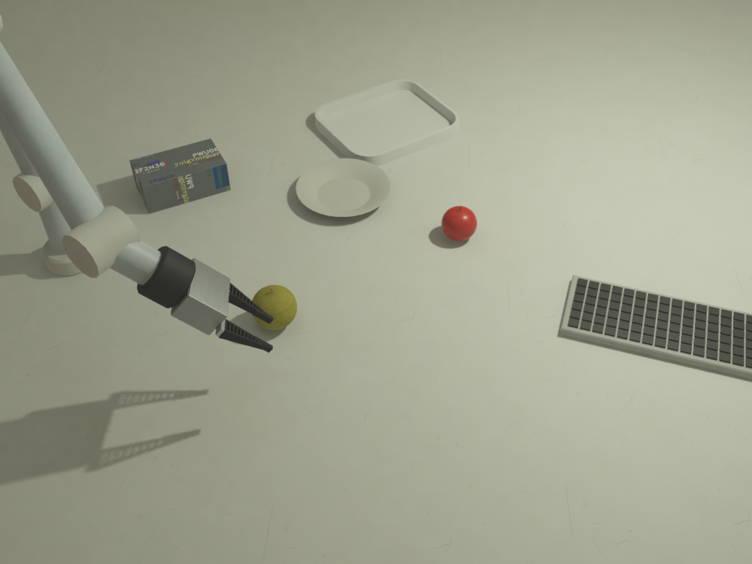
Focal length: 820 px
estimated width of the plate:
0.18 m
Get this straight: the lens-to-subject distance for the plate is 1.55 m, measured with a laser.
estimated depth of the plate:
1.55 m
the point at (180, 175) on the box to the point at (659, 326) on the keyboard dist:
0.86 m
